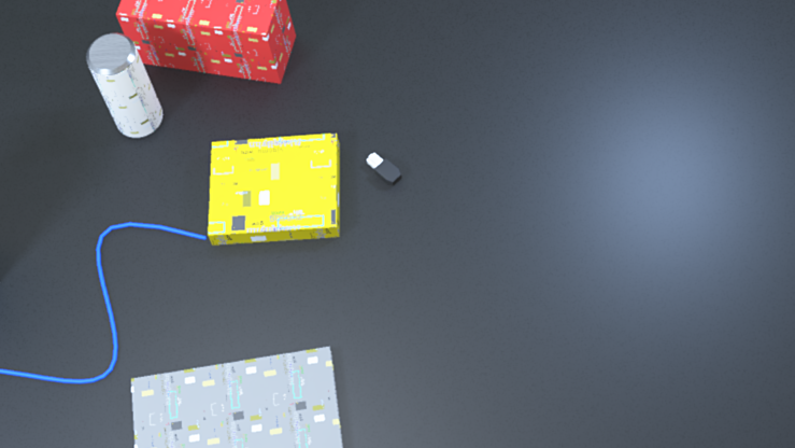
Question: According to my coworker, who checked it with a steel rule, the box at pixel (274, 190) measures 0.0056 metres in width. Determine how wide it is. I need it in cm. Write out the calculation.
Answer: 0.0056 metres can't be right, so I'll go by the picture.
Distance ≈ 180.2 cm
Edge pixels: (209, 193), (339, 185)
Span in pixels = sqrt((339 - 209)^2 + (193 - 185)^2) = 130 px
Focal length ≈ 1710 px
Actual span = distance * span in pixels / focal length = 180.2 * 130 / 1710 = 13.7 cm
